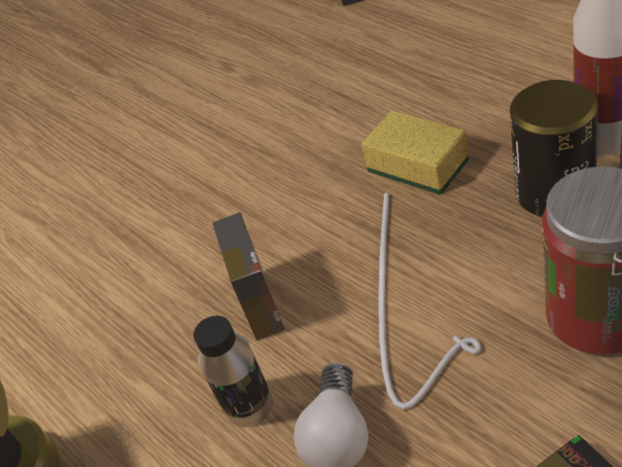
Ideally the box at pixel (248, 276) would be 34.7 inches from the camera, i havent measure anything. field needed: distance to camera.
The distance from the camera to the box at pixel (248, 276) is 28.1 inches.

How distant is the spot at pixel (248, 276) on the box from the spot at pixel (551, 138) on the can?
From the spot at pixel (551, 138) on the can to the spot at pixel (248, 276) on the box it is 11.1 inches.

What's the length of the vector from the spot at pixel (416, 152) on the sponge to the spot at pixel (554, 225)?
Going straight from the spot at pixel (416, 152) on the sponge to the spot at pixel (554, 225) covers 9.8 inches.

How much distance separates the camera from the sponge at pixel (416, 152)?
The z-distance from the camera to the sponge at pixel (416, 152) is 33 inches.

